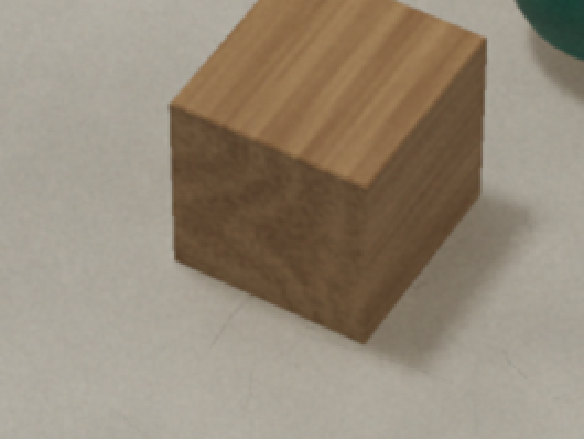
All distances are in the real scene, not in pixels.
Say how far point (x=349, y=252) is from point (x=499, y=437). 43 millimetres
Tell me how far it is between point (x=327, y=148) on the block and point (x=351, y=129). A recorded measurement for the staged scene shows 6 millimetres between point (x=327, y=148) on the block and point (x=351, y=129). 6 millimetres
